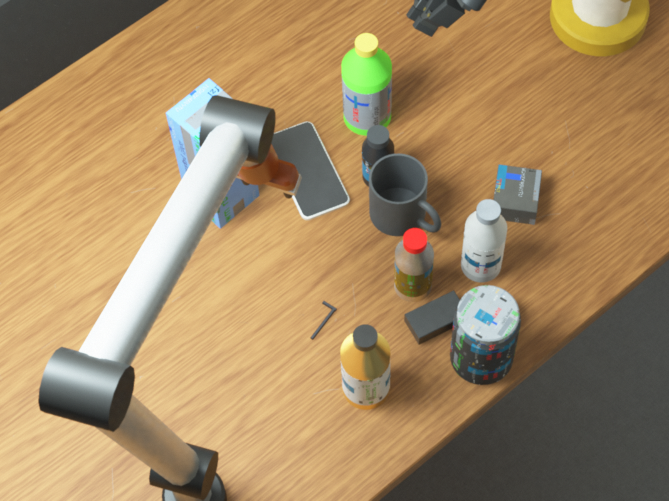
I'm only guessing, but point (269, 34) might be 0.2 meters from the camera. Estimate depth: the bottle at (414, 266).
Somewhere near 1.82 meters.
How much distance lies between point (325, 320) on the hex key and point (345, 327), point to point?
About 0.03 meters, straight-line.
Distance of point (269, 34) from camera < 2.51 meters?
yes
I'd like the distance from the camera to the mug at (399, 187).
I'd say 1.98 meters.
